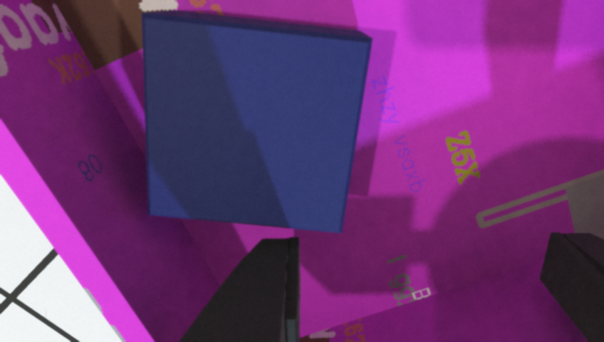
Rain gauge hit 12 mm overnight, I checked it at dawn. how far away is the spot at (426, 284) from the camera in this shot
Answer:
Estimated at 131 mm.
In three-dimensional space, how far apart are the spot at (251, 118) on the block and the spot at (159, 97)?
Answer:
Roughly 19 mm.
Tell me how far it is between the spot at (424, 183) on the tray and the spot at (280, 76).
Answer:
About 55 mm apart.
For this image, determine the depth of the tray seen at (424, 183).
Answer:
It's roughly 119 mm from the lens.
